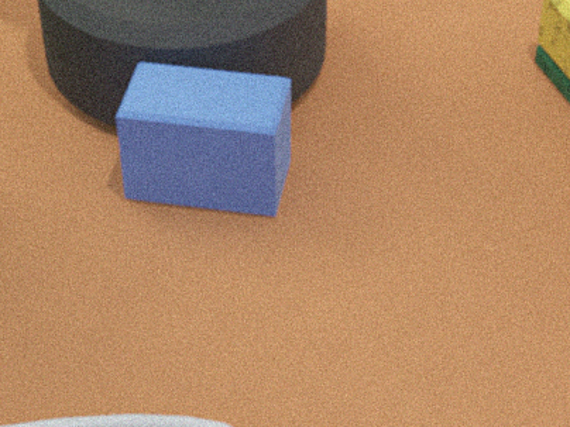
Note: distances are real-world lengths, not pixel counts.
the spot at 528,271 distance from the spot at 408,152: 48 millimetres
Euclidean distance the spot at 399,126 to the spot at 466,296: 61 millimetres
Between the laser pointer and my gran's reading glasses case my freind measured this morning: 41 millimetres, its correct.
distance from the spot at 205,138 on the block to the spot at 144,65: 26 millimetres
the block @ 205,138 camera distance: 321 millimetres
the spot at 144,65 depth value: 333 millimetres
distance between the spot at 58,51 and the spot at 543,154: 124 millimetres
